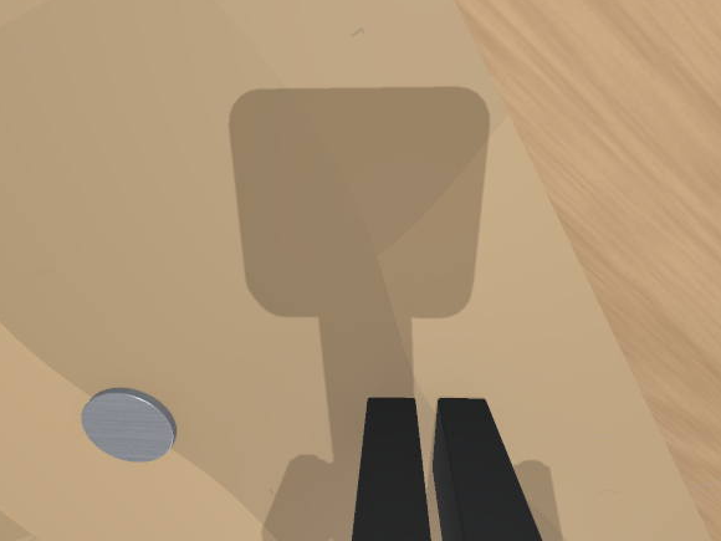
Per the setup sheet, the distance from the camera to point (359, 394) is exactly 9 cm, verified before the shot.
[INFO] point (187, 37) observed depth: 6 cm
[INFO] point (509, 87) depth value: 6 cm
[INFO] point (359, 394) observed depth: 9 cm
